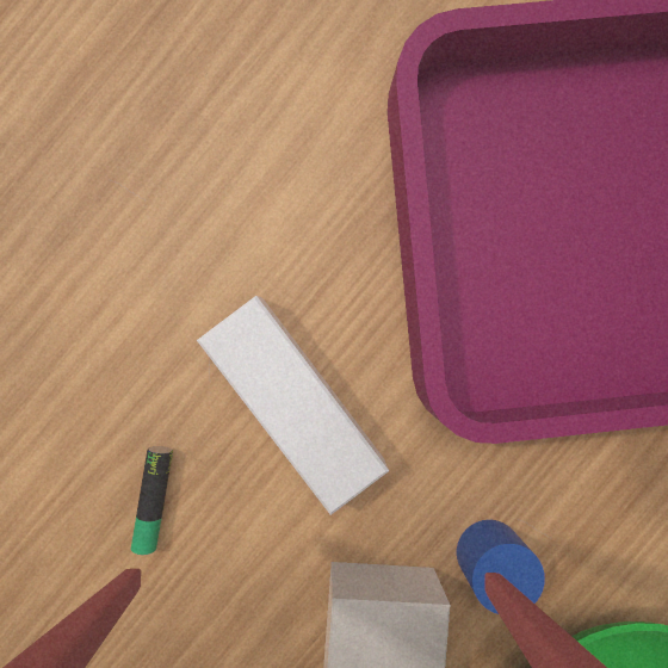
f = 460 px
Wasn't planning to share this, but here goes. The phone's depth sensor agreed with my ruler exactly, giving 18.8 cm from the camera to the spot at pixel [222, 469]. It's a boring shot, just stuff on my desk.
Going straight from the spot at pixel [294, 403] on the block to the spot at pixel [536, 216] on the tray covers 12.2 cm.
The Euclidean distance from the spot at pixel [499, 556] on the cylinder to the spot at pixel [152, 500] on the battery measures 13.3 cm.
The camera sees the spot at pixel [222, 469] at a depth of 18.8 cm.
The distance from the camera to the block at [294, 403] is 16.8 cm.
